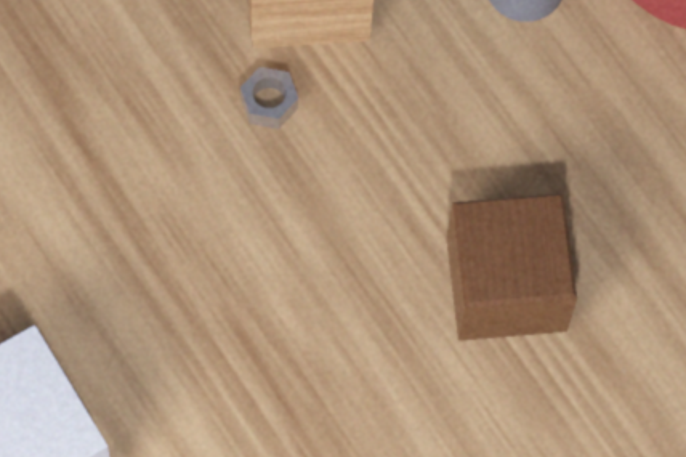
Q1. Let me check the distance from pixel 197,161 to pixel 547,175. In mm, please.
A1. 130 millimeters.

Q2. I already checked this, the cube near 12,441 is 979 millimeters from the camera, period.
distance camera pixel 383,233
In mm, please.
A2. 1063 millimeters.

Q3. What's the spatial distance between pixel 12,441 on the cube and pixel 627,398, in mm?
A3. 225 millimeters.

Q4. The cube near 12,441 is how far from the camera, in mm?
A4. 979 millimeters.

